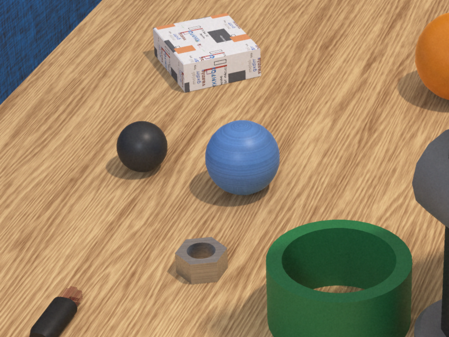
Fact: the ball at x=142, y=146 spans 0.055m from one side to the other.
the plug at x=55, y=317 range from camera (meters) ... 1.472
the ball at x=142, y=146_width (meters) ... 0.055
